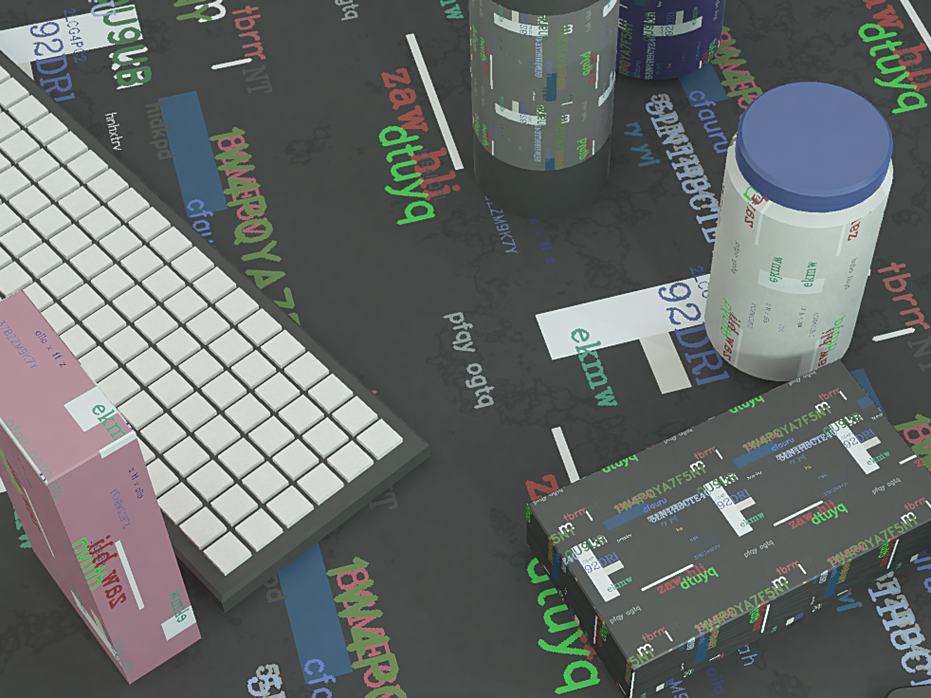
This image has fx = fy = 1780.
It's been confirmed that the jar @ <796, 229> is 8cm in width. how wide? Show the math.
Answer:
Actual span ≈ 8.0 cm, as given
There's nothing to calculate: the width is 8.0 cm.
